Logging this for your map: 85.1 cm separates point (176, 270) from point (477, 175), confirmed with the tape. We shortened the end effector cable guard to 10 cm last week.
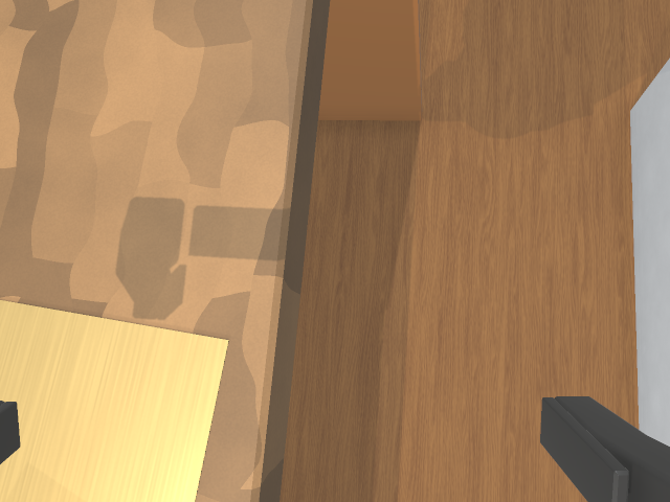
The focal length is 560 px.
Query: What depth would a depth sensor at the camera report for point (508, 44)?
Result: Approx. 101 cm
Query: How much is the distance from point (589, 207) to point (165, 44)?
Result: Approx. 86.8 cm
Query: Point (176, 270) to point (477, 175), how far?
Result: 85.1 cm
